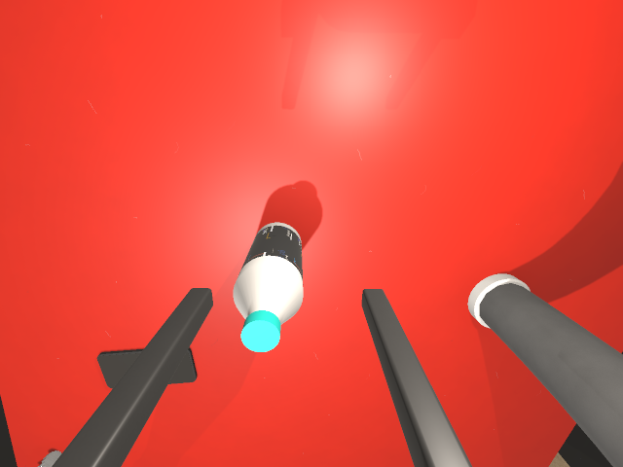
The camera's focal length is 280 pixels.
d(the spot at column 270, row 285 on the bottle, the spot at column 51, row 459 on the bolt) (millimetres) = 612
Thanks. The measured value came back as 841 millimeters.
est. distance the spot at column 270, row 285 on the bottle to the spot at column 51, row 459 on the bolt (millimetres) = 841
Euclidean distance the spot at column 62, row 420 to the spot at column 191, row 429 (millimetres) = 303
